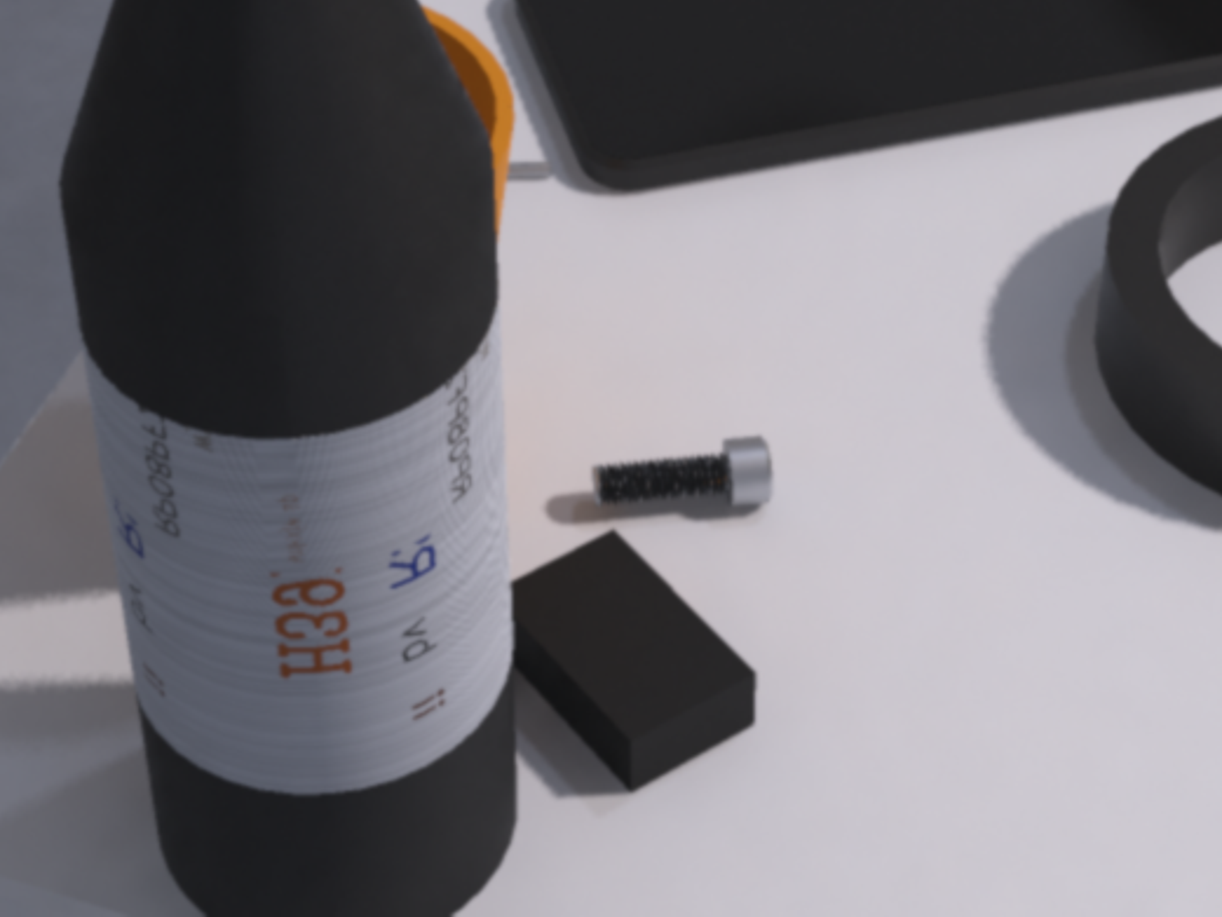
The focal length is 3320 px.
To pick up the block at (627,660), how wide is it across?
I'd estimate 0.028 meters.
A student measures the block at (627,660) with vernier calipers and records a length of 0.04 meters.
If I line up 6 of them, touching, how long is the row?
That comes to 0.24 meters.
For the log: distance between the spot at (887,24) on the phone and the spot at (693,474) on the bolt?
0.127 meters
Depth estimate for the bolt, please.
The camera is 0.546 meters from the bolt.
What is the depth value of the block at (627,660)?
That's 0.51 meters.
